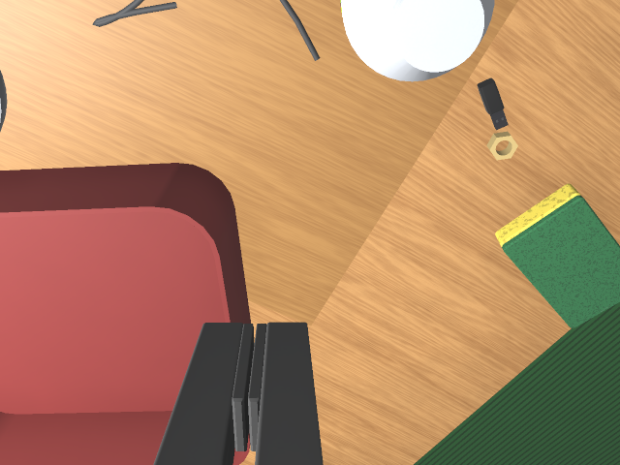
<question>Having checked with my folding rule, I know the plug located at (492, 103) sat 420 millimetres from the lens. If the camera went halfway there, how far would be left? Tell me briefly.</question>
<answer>It works out to 210 millimetres.</answer>
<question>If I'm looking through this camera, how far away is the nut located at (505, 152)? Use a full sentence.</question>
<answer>Relative to the camera, the nut located at (505, 152) sits at a depth of 446 millimetres.</answer>
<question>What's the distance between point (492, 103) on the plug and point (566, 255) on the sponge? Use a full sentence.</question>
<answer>The straight-line distance between point (492, 103) on the plug and point (566, 255) on the sponge is 145 millimetres.</answer>
